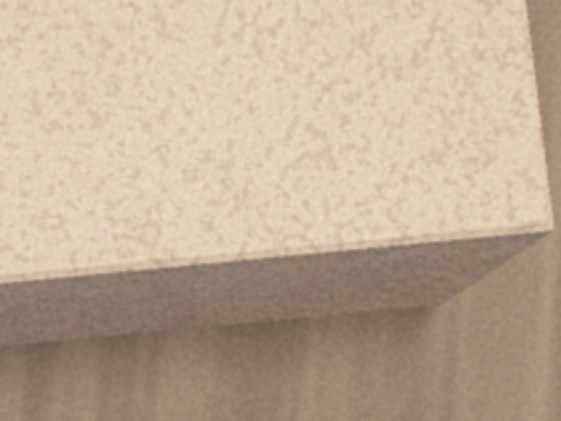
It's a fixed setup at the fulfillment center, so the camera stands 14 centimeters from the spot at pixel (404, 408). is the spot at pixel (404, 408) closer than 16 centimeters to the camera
Yes.
